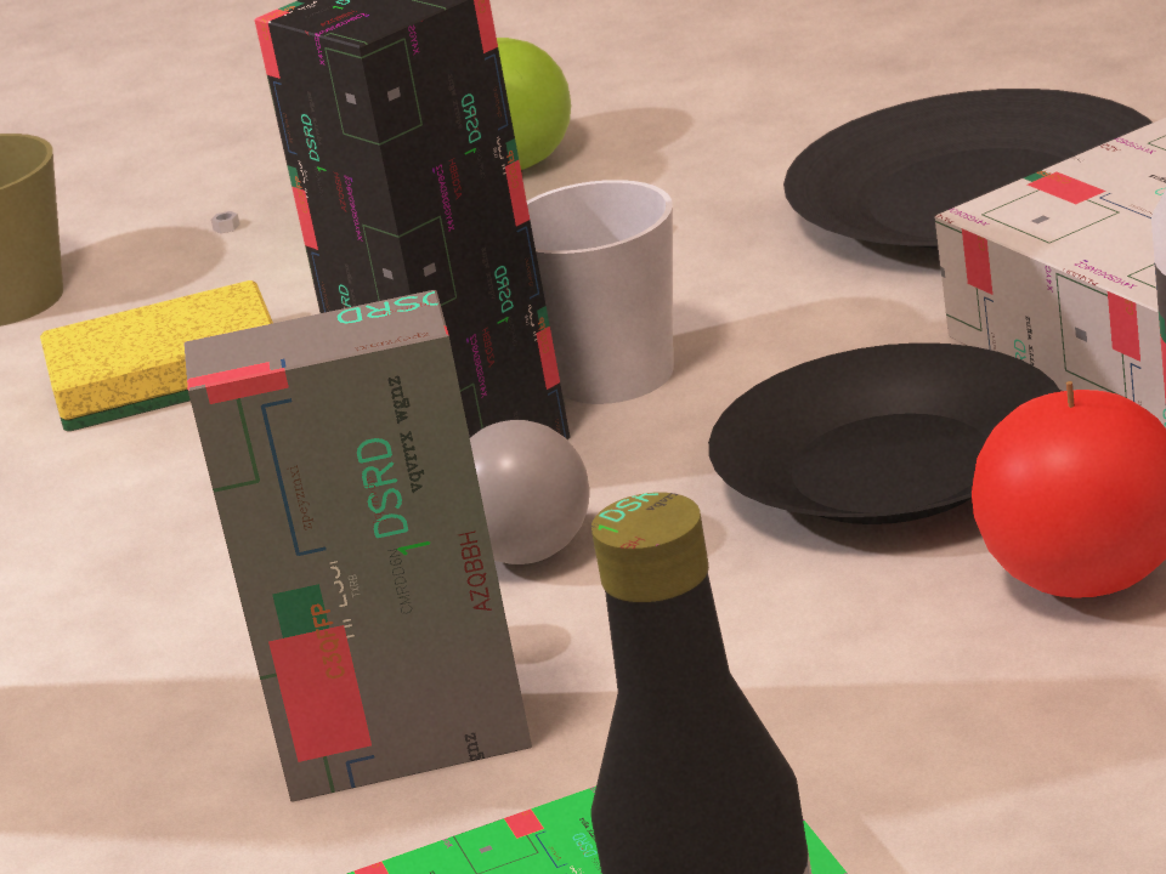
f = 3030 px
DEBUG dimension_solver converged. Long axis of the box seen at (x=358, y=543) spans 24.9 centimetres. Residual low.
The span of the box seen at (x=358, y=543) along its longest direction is 24.9 centimetres.
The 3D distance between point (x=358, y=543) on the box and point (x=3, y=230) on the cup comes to 71 centimetres.
